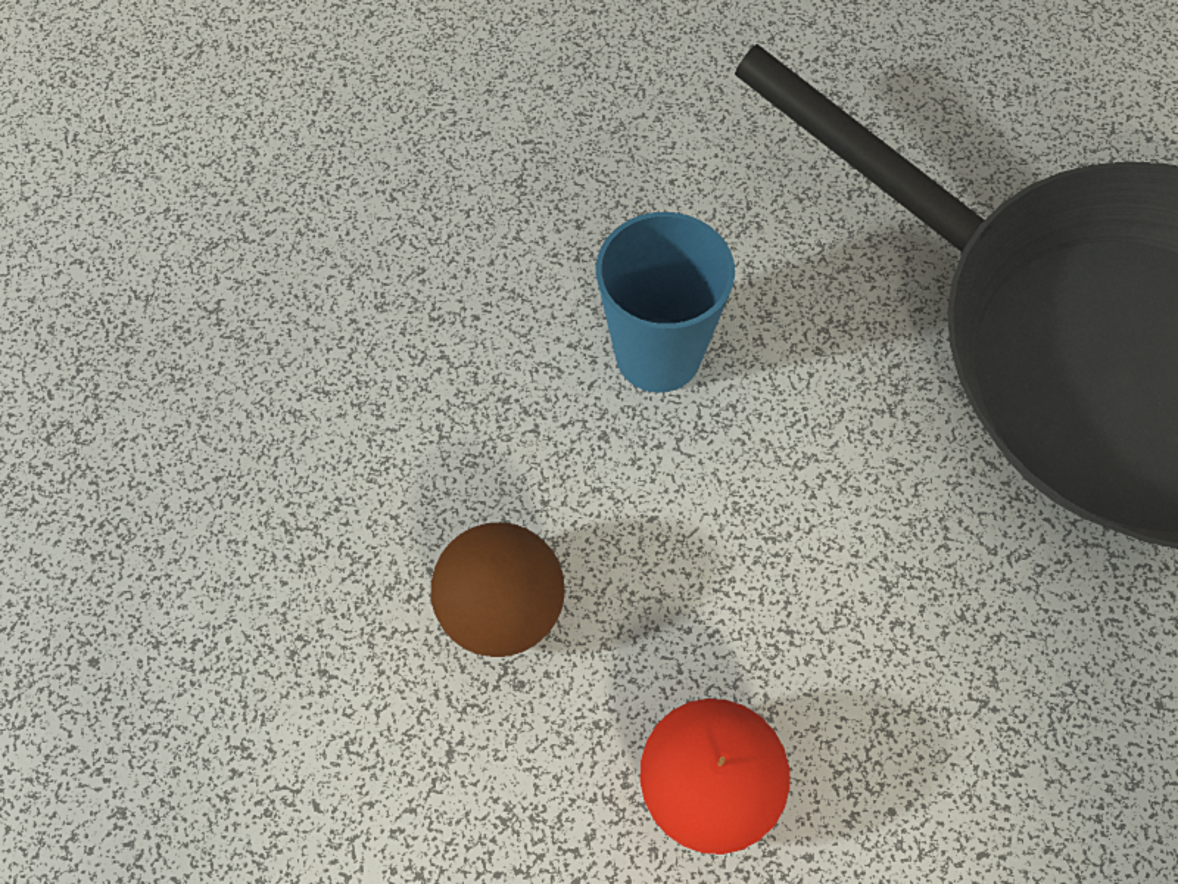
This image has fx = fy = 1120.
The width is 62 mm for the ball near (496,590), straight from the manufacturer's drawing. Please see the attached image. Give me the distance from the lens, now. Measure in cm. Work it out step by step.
True span = 6.2 cm (as stated)
Edge pixels: (449, 637), (544, 542)
Span in the image = √((544 - 449)² + (637 - 542)²) = 134 px
Distance = focal length · true span / span in the image = 1120 · 6.2 / 134 = 51.8 cm
